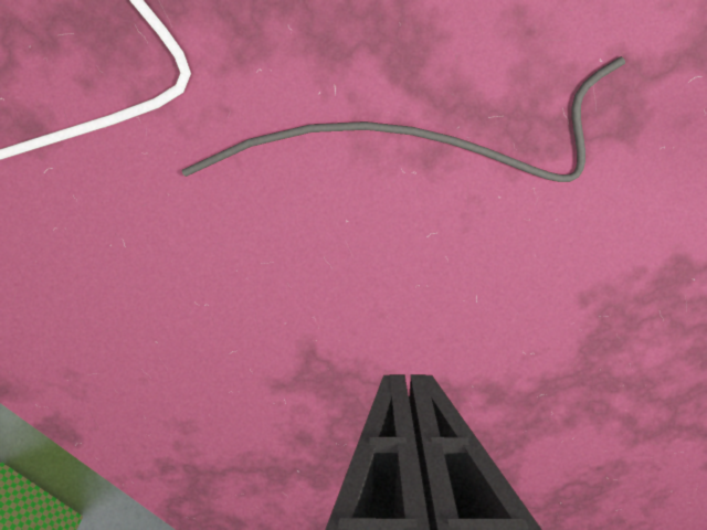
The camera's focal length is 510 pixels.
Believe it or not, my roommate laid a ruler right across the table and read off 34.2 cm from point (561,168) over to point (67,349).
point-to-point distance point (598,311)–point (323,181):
20.2 cm
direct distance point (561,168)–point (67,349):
34.2 cm
